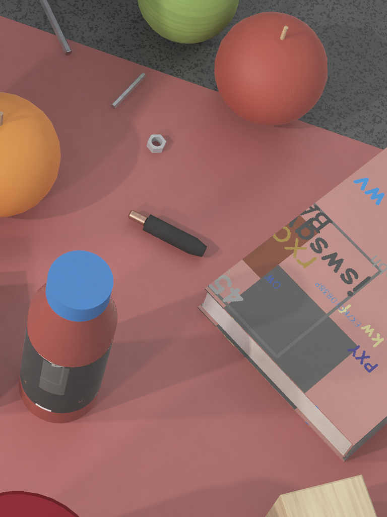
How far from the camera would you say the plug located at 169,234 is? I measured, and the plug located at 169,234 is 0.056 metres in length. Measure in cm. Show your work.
Physical size ≈ 5.6 cm (as stated)
Opposite edges: (129, 213), (204, 251)
Size in the image = √((204 - 129)² + (251 - 213)²) = 84 px
Focal length ≈ 1420 px
Distance = focal length · physical size / size in the image = 1420 · 5.6 / 84 = 94.7 cm
